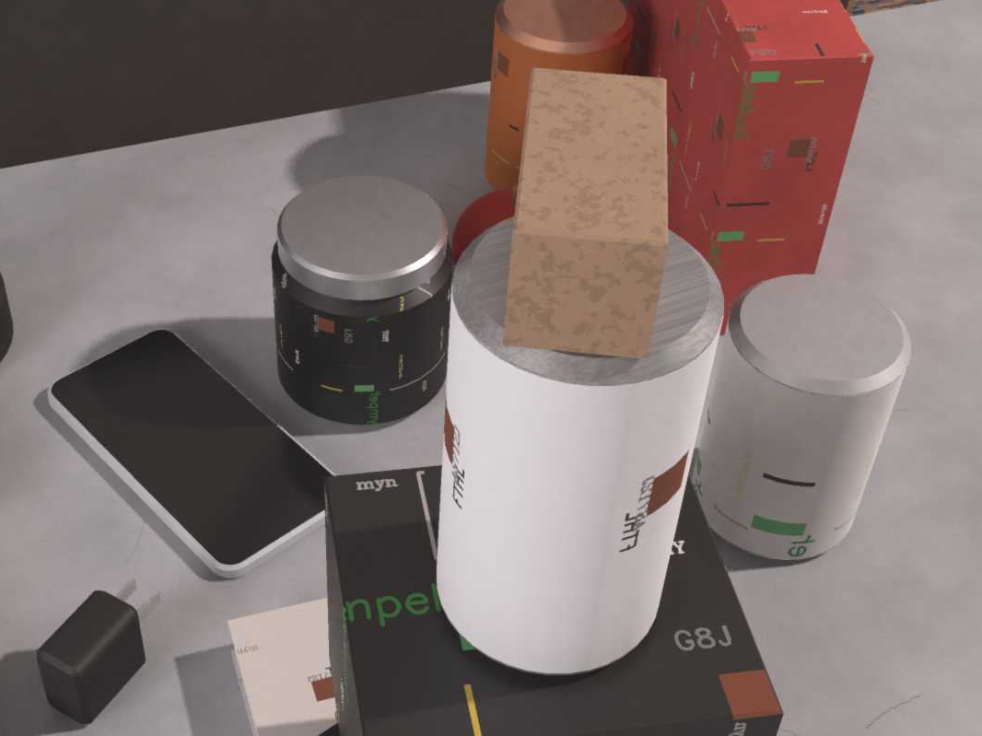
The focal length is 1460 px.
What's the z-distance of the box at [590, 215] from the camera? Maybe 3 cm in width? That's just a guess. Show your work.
True span ≈ 3.3 cm
Edge pixels: (516, 205), (667, 219)
Span in the image = √((667 − 516)² + (219 − 205)²) = 152 px
Depth = focal length × true span / span in the image = 1460 × 3.3 / 152 = 31.7 cm
